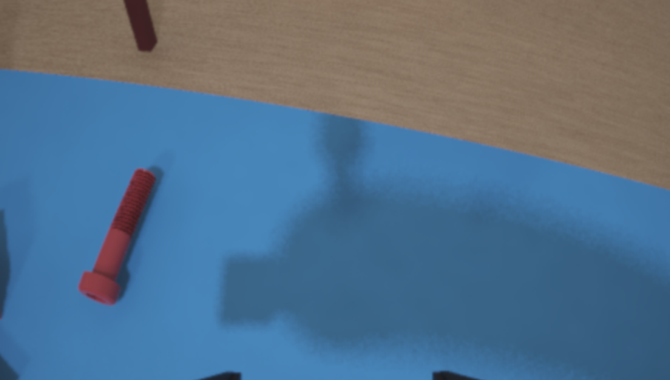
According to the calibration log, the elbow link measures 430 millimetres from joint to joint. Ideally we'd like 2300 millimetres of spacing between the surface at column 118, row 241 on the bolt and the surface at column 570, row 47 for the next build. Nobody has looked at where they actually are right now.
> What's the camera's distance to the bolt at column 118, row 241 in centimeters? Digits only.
23.7
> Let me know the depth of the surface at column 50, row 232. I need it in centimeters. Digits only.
25.6
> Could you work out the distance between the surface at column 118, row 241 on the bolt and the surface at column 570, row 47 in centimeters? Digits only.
198.6
